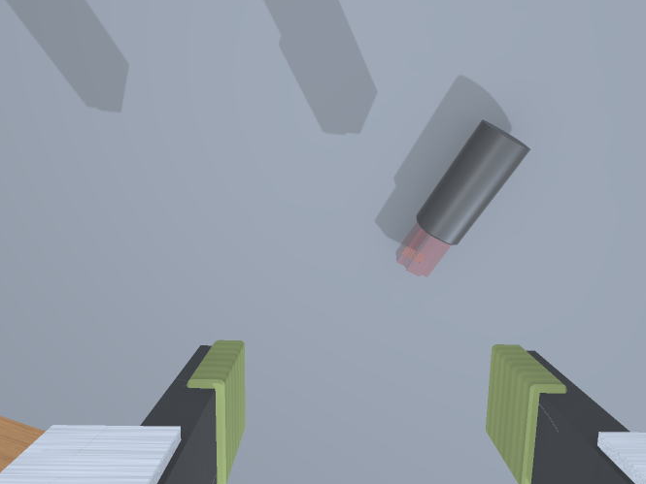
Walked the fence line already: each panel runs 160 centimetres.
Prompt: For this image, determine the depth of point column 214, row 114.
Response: approx. 13.1 centimetres

